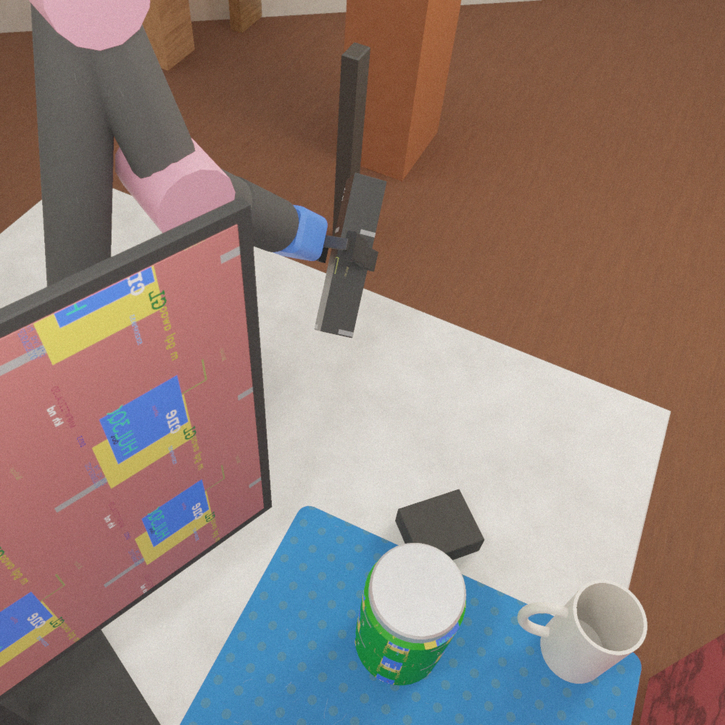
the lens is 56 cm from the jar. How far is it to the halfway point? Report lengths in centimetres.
28 cm

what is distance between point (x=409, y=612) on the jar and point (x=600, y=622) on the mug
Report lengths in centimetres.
about 24.3 cm

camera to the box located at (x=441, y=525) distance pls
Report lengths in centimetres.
about 73.4 cm

